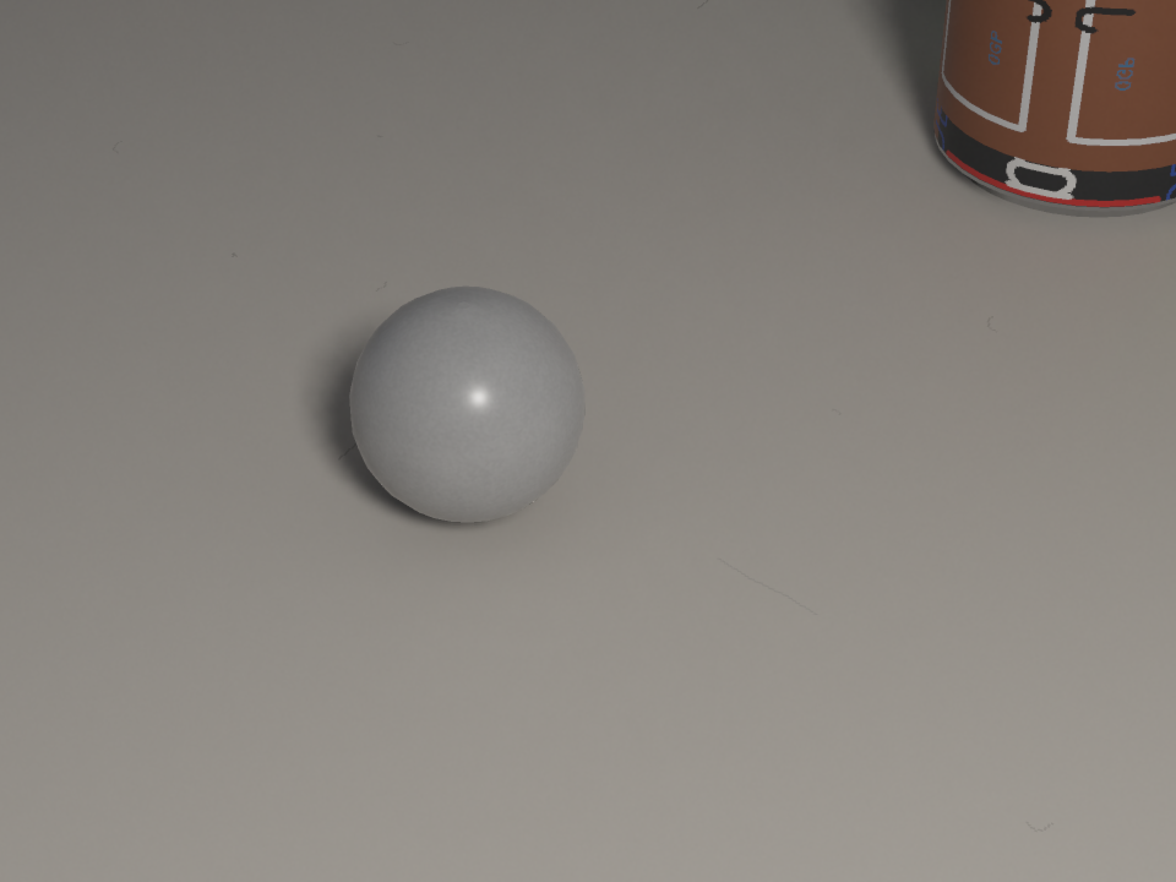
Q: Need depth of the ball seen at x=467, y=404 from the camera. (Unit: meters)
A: 0.389 metres
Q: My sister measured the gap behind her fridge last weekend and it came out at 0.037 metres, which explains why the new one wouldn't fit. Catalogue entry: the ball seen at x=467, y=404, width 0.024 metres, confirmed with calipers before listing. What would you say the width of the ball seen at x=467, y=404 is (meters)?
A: 0.024 metres
